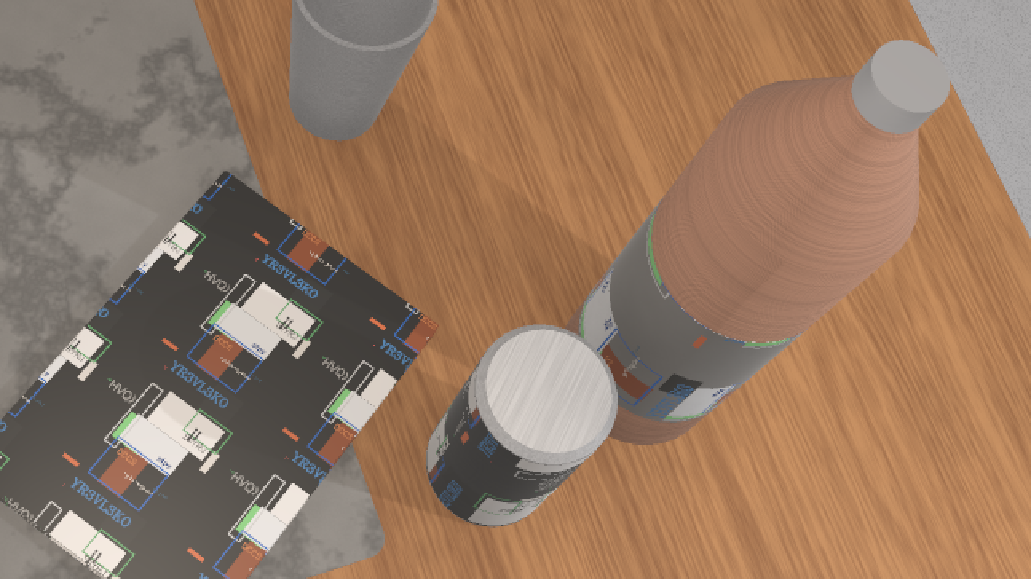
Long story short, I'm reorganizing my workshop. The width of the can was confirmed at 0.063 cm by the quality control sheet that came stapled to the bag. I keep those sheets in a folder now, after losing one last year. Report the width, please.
Roughly 0.063 metres. The 0.063 cm figure must have the wrong number or unit.
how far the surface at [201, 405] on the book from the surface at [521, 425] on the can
Estimated: 0.179 metres.
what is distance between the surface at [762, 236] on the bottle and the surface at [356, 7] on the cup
Roughly 0.307 metres.
